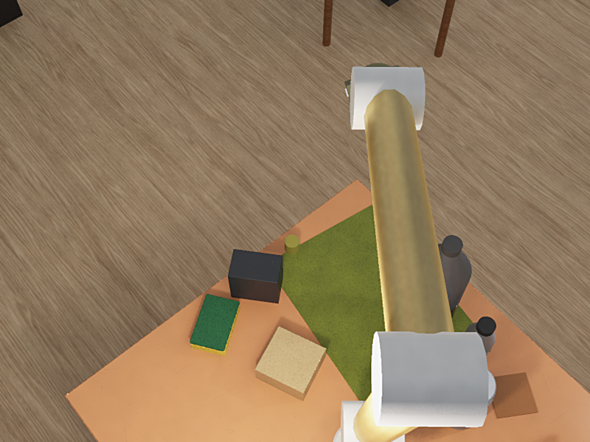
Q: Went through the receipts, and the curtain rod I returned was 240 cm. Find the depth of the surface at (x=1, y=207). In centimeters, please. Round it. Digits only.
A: 223
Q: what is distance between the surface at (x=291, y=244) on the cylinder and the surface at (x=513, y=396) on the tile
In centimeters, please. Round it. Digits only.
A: 49
